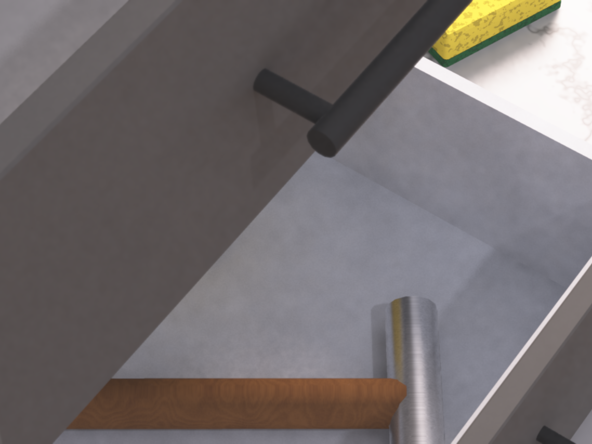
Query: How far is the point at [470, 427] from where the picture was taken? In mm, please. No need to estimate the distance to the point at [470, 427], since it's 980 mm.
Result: 980 mm
